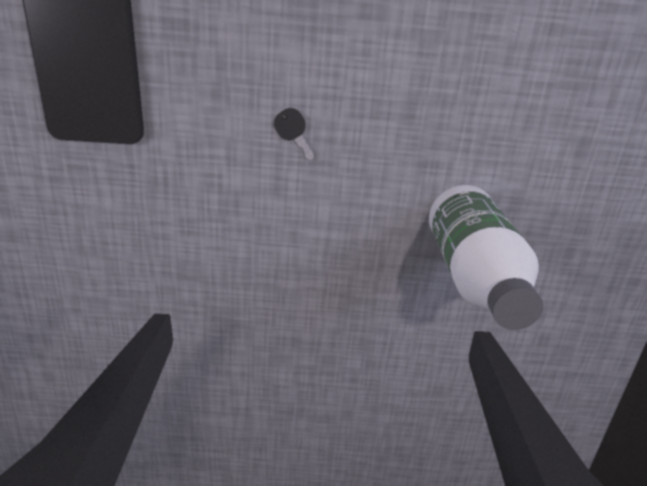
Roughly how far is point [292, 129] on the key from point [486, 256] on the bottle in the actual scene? ~7.1 in.
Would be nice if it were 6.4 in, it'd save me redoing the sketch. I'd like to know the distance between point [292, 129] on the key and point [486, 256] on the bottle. ~7.1 in.
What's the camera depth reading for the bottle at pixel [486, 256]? ~12.7 in.
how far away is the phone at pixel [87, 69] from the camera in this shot ~14.8 in.
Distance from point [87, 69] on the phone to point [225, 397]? ~13.3 in.
